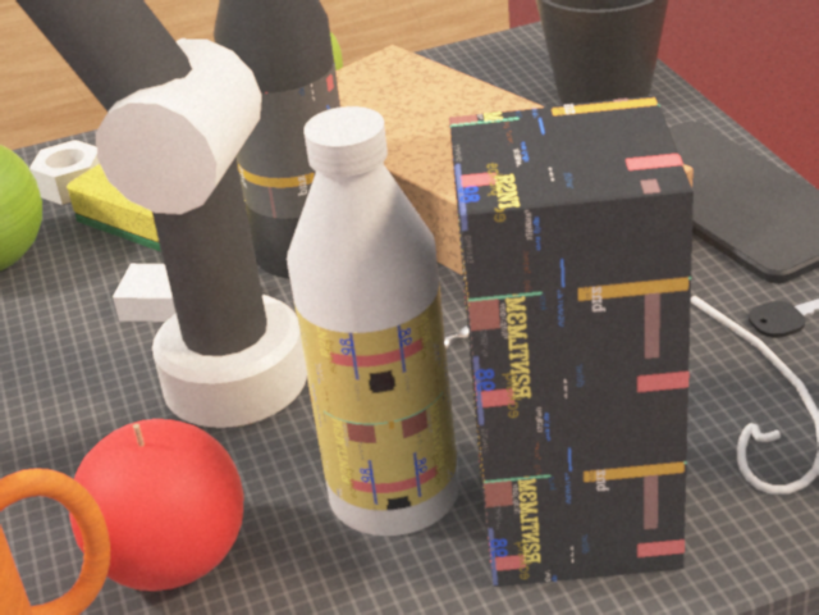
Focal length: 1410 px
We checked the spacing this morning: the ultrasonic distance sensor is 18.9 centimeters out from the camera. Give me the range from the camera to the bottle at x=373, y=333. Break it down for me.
Real size ≈ 5.7 cm
Edge pixels: (300, 329), (441, 313)
Size in the image = √((441 − 300)² + (329 − 313)²) = 142 px
Depth = focal length × real size / size in the image = 1410 × 5.7 / 142 = 56.6 cm
